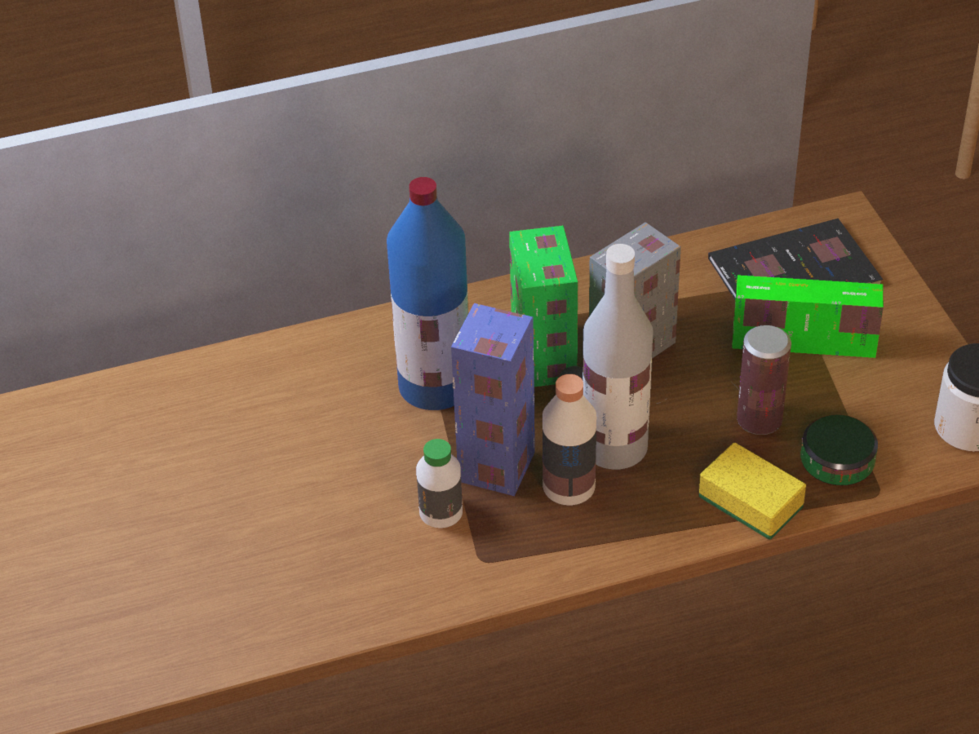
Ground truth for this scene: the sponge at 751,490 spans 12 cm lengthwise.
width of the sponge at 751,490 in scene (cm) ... 8
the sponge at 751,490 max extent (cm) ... 12
